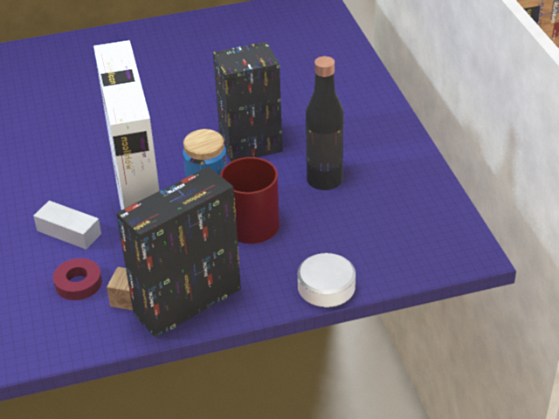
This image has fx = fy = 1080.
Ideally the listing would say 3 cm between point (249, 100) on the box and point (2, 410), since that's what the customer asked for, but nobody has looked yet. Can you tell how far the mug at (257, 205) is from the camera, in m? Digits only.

1.63

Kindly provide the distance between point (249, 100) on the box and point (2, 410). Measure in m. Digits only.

1.27

